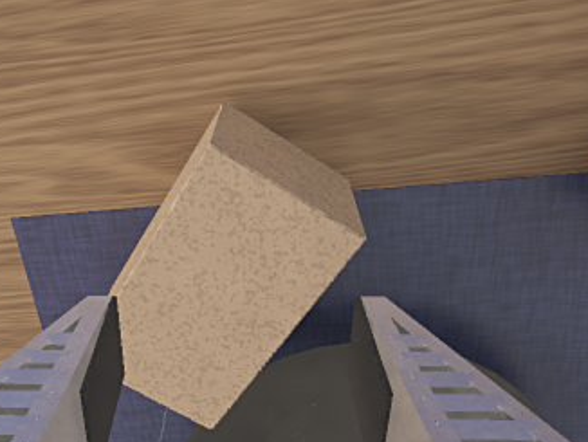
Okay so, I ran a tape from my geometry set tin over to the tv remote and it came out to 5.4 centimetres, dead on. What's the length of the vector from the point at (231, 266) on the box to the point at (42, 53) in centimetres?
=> 11.2
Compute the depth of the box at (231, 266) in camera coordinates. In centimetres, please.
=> 20.1
